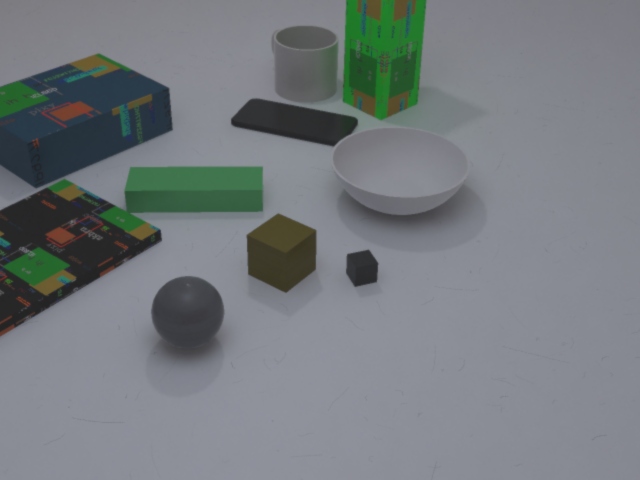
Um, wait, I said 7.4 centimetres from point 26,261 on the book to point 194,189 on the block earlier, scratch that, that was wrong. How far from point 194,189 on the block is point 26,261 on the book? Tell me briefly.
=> About 19.8 centimetres, straight-line.
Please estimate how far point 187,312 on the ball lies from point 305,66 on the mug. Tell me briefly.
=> Looks like 53.2 centimetres.
